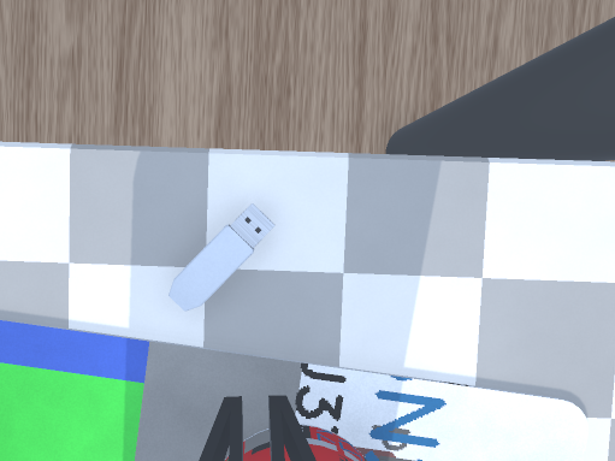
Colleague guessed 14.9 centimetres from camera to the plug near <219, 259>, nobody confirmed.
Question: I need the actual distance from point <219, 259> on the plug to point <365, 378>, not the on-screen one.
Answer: About 7.3 centimetres apart.

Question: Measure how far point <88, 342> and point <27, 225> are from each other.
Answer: Just about 5.1 centimetres.

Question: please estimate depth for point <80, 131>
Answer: About 78.4 centimetres.

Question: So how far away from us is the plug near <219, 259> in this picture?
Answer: That's 18.6 centimetres.

